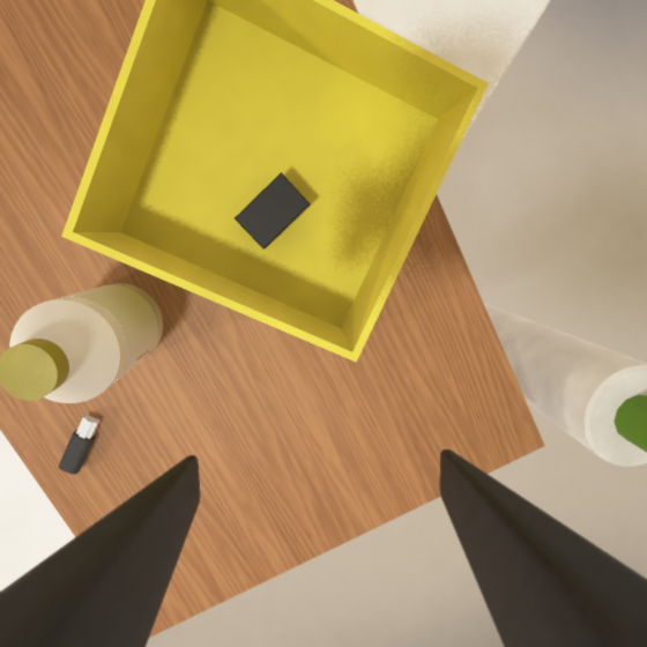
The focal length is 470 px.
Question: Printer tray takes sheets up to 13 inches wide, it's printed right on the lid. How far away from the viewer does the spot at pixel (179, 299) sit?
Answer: 14.6 inches

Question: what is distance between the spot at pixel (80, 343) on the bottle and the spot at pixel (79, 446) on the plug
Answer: 6 inches

